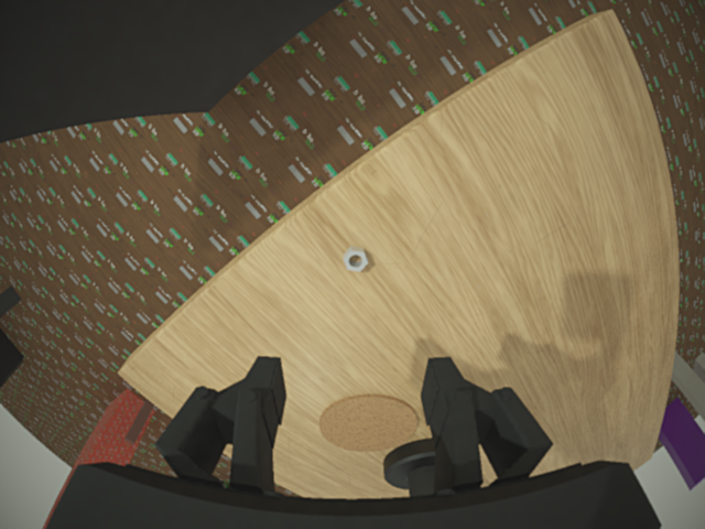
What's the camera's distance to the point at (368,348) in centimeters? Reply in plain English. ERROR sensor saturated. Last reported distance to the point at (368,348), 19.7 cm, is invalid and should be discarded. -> The range from the camera to the point at (368,348) is 22.9 cm.
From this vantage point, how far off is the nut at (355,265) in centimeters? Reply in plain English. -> Along the camera's viewing axis, the nut at (355,265) is 19.5 cm out.
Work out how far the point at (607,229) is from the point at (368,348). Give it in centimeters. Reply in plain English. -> In the real scene, the point at (607,229) and the point at (368,348) are separated by 20.2 cm, point to point.
